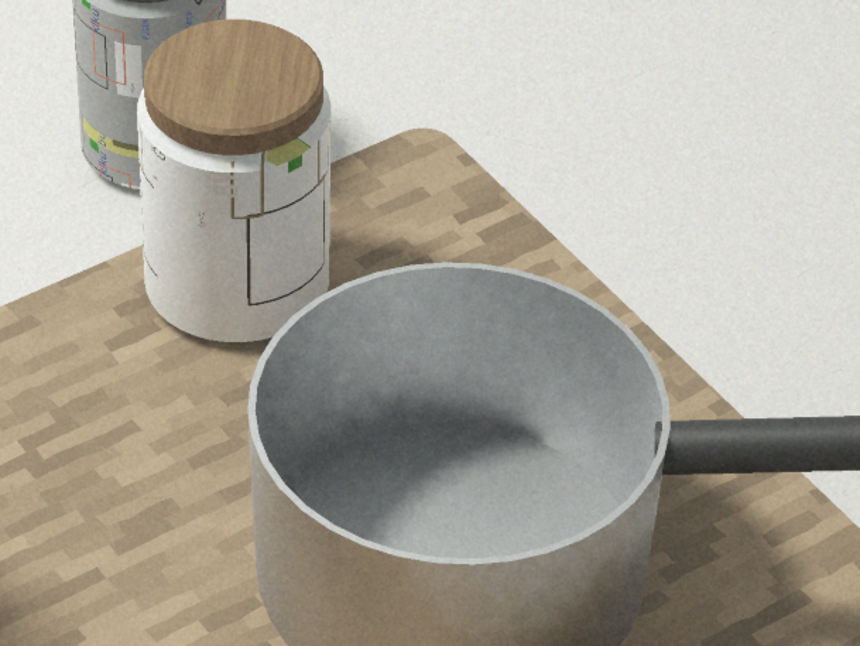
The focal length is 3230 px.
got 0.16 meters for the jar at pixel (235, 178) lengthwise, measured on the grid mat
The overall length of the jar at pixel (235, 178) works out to 0.16 meters.
